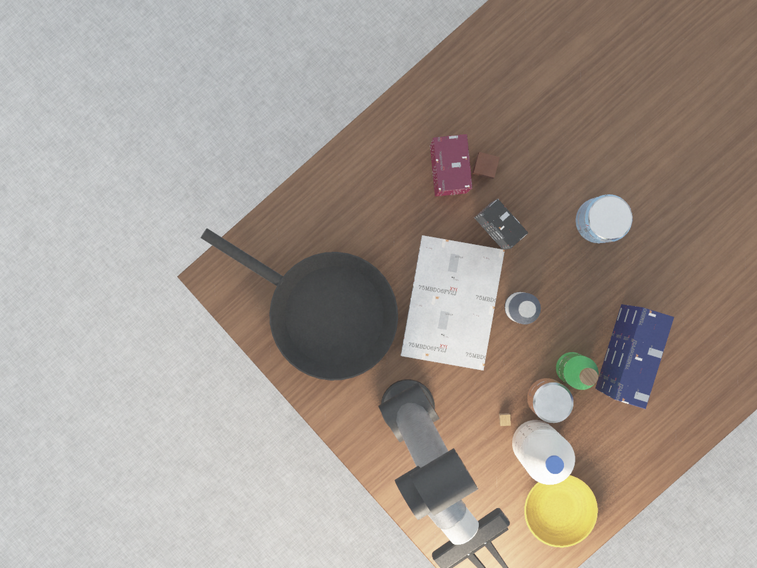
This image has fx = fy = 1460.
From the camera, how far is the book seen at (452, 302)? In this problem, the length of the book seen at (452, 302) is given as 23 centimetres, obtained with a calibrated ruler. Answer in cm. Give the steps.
Actual span = 23.0 cm, as given
Opposite edges: (442, 362), (463, 242)
Span in the image = √((463 − 442)² + (362 − 242)²) = 122 px
Distance from the camera = focal length × actual span / span in the image = 1460 × 23.0 / 122 = 275.2 cm
